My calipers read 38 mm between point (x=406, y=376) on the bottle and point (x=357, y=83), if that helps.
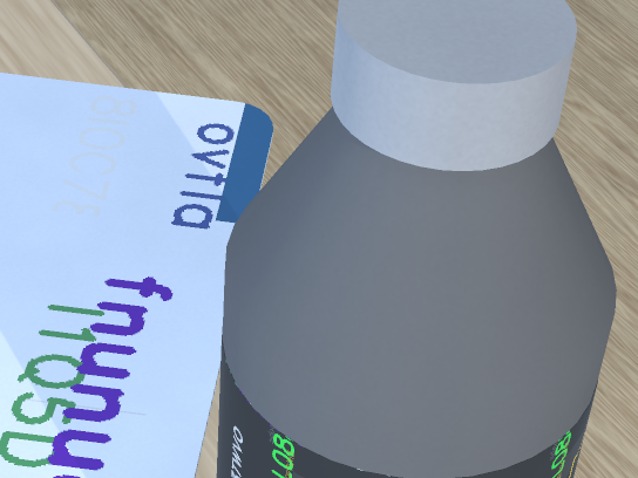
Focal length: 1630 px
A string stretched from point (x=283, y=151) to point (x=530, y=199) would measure 1667 mm.
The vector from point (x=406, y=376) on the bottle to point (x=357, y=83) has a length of 38 mm.
